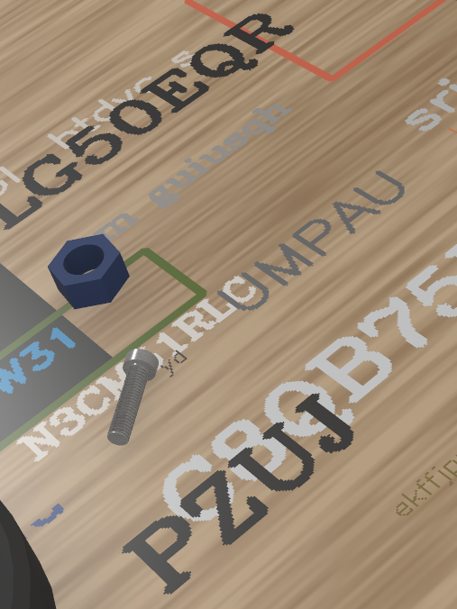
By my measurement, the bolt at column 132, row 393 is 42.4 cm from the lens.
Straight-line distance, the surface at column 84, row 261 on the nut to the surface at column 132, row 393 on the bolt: 6.7 cm.
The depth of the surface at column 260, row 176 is 49 cm.
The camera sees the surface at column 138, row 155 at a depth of 51.3 cm.
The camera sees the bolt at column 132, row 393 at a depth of 42.4 cm.
